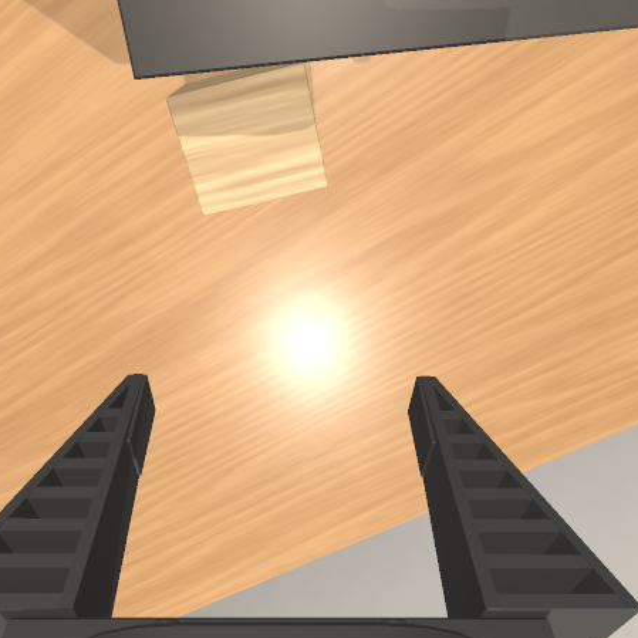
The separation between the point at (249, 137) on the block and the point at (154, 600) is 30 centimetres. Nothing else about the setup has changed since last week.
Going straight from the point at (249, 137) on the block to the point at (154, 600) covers 30 centimetres.
